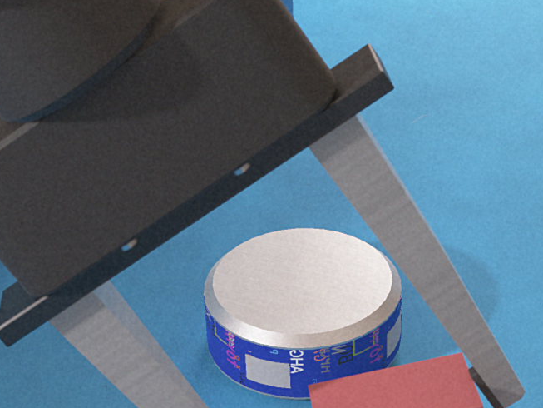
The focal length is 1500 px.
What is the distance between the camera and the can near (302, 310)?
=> Somewhere near 626 mm.
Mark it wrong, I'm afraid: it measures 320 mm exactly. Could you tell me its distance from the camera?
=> The depth is 320 mm.
